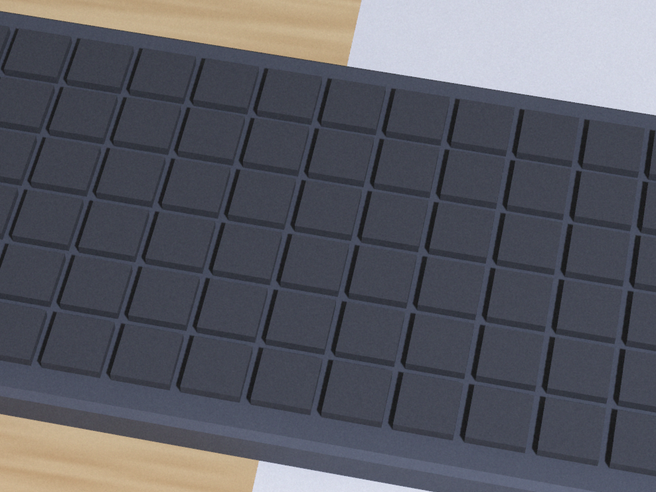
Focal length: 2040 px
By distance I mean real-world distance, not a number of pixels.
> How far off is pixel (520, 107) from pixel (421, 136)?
0.032 m
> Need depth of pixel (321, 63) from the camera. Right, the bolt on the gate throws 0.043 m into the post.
0.604 m
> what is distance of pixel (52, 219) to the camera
0.567 m
